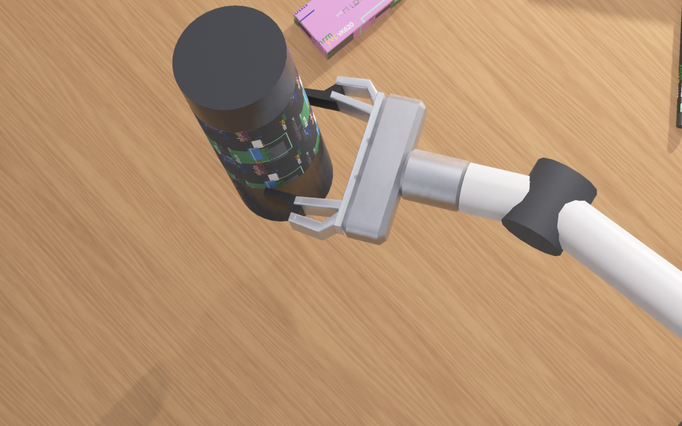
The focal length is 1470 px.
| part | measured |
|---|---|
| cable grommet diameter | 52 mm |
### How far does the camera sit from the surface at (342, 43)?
Around 1466 mm.

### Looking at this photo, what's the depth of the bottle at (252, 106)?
About 1095 mm from the camera.

